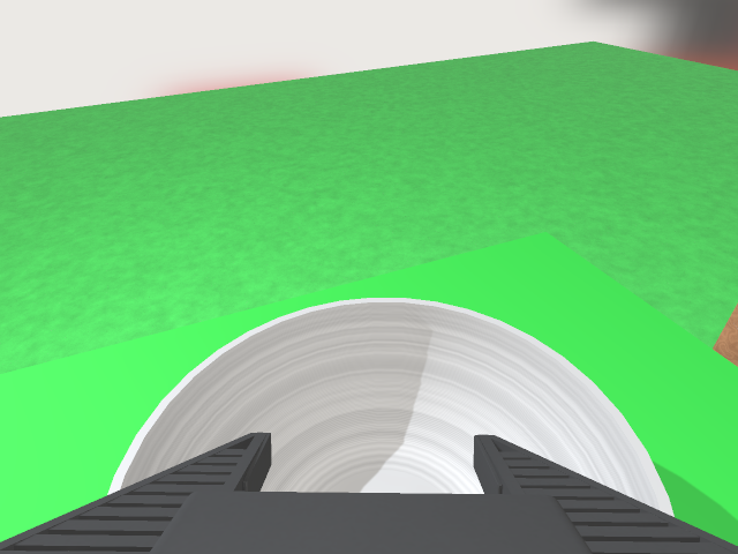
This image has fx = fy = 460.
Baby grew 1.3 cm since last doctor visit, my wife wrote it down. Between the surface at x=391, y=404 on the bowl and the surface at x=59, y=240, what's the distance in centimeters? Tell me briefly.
Around 234.8 centimeters, point to point.
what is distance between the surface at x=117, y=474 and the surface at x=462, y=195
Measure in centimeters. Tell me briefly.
approx 227.1 centimeters
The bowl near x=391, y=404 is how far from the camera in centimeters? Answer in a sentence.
Its depth is about 19.6 centimeters.
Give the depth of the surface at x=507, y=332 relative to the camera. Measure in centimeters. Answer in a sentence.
Its depth is about 17.2 centimeters.
